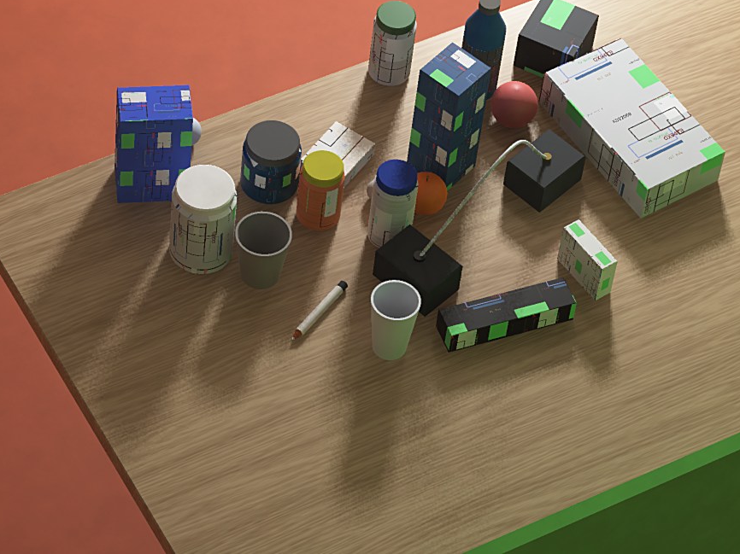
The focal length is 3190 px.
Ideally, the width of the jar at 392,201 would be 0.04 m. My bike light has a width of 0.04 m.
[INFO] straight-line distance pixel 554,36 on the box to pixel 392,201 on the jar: 0.43 m
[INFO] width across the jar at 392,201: 0.06 m
